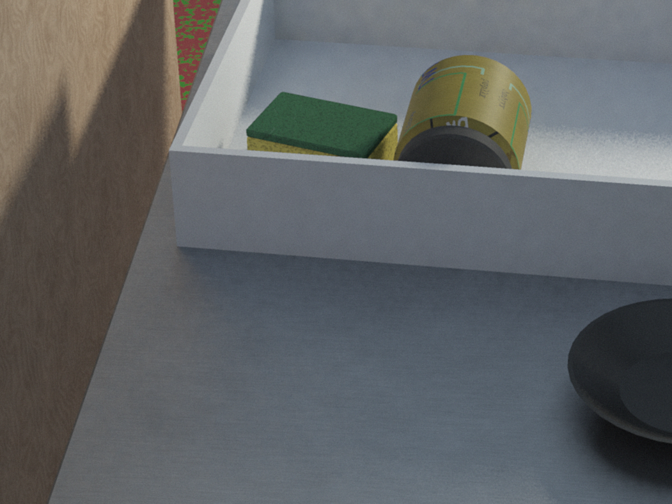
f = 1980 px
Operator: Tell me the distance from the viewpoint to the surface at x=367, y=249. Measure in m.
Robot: 1.31 metres.
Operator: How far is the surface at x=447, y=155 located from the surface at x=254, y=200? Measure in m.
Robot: 0.13 metres.
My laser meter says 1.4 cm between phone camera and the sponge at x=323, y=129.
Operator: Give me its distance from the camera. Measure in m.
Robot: 1.4 cm can't be right. It looks like about 1.38 metres.
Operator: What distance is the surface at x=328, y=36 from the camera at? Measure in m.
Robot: 1.56 metres.
